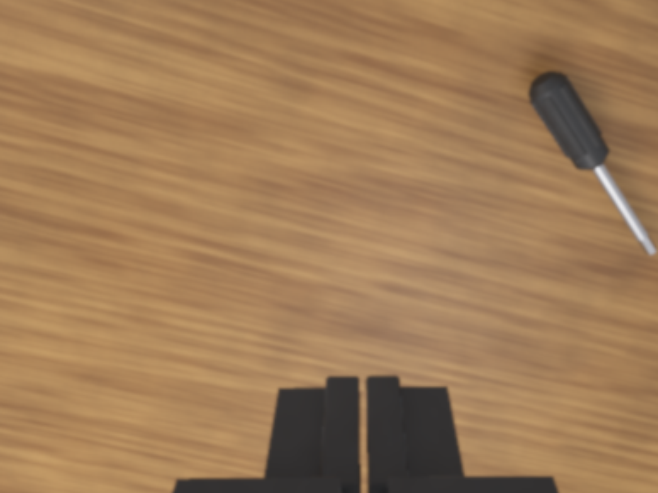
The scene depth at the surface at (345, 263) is 30cm.
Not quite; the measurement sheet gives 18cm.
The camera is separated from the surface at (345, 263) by 18cm.
